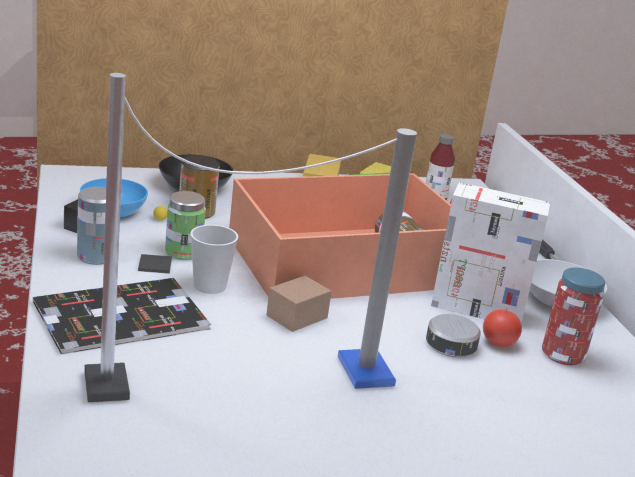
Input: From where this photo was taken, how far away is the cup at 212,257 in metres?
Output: 1.55
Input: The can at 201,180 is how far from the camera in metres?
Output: 1.81
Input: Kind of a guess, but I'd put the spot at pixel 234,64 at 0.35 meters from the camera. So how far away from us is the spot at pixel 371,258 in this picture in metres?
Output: 1.62
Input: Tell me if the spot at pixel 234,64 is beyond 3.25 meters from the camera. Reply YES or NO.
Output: NO
